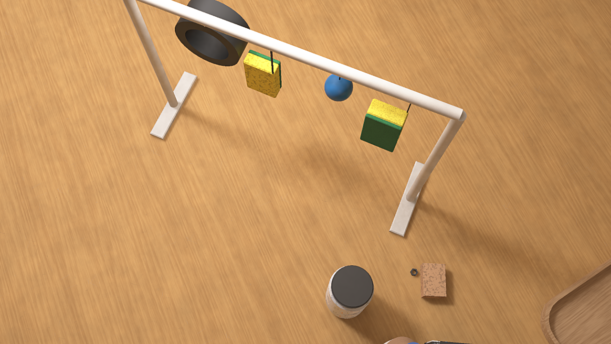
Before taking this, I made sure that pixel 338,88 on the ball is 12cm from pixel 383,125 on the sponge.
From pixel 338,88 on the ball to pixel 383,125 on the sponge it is 12cm.
